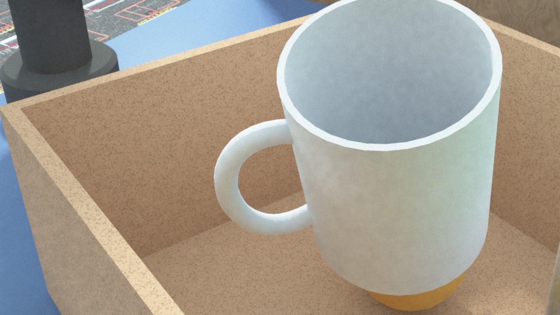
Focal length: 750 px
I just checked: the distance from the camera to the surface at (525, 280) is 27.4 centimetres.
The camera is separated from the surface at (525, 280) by 27.4 centimetres.
